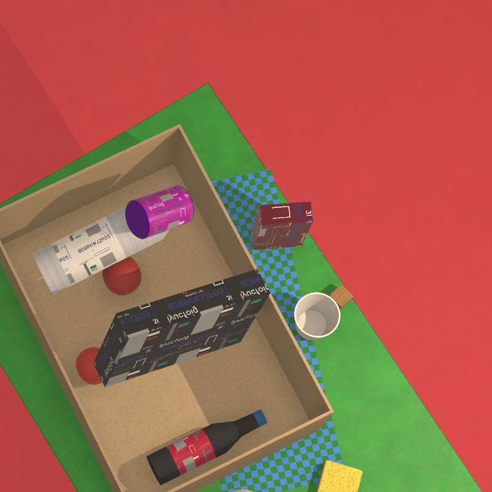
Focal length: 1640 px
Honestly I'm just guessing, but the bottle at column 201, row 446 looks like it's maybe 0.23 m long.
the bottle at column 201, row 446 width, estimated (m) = 0.06
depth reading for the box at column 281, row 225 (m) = 3.03
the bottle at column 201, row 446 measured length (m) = 0.24
